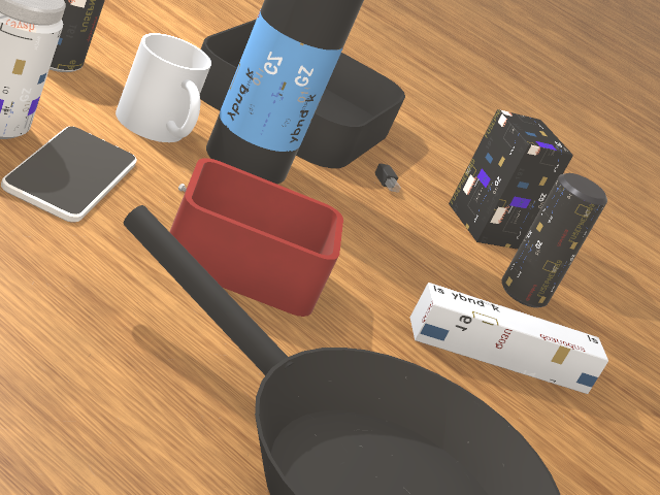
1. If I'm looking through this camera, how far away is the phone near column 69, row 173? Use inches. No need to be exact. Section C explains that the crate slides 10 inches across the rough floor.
~43 inches.
